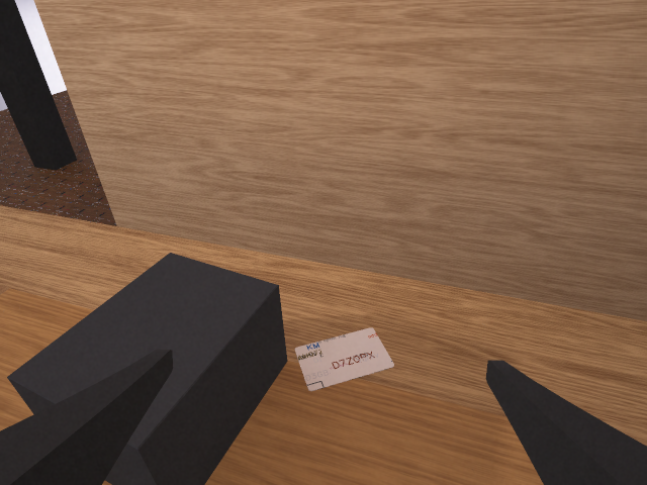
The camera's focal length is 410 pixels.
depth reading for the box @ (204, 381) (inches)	10.8
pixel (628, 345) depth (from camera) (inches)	16
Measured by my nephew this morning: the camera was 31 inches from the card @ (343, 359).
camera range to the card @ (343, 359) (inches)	31
